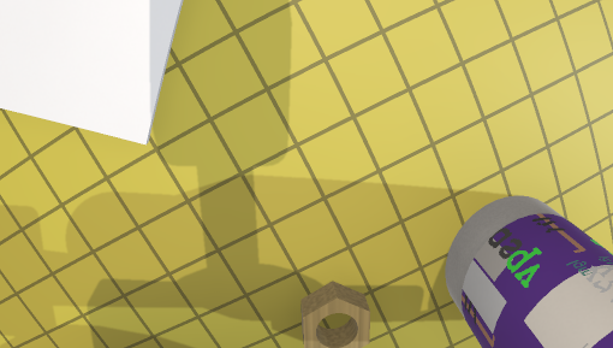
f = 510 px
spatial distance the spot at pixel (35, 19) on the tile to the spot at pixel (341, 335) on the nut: 12.5 cm
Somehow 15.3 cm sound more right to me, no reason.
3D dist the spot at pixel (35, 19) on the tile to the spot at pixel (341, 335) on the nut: 12.5 cm
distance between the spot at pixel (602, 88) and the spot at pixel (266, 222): 11 cm
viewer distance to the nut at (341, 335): 14.7 cm
